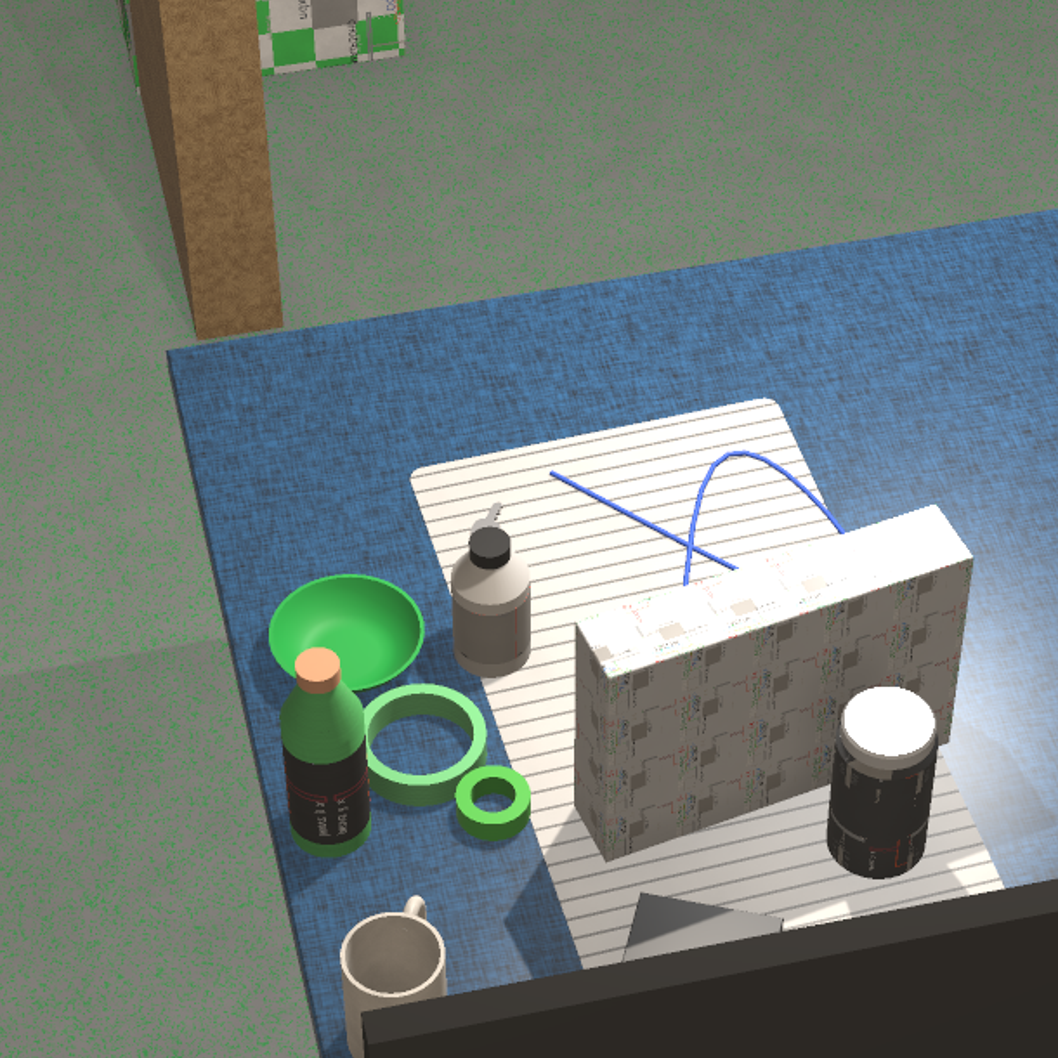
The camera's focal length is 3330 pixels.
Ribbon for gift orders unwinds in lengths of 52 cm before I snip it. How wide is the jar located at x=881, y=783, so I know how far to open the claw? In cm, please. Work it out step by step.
Distance ≈ 224.5 cm
Endpoints: (831, 778), (931, 787)
Size in pixels = sqrt((931 - 831)^2 + (787 - 778)^2) = 100 px
Actual size = distance * size in pixels / focal length = 224.5 * 100 / 3330 = 6.7 cm
